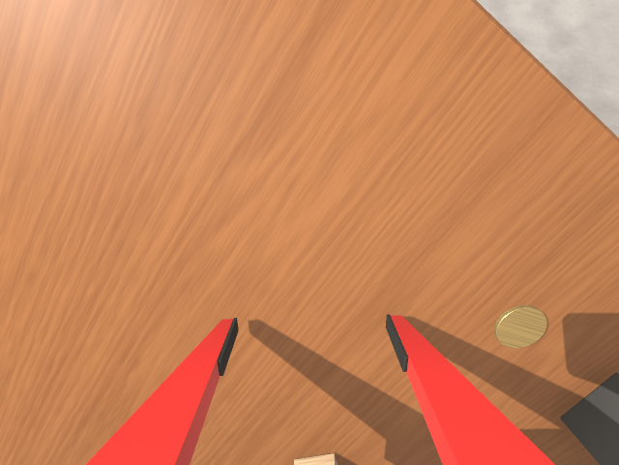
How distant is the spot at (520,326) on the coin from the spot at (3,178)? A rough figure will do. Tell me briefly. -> About 21 cm, straight-line.
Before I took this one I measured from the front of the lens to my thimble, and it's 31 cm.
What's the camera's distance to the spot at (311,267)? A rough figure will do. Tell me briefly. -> I'd say 11 cm.
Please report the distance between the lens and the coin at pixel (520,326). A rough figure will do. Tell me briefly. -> The depth is 12 cm.
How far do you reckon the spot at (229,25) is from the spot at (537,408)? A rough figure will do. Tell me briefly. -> My estimate is 21 cm.
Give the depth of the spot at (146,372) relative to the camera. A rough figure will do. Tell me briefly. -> 13 cm, roughly.
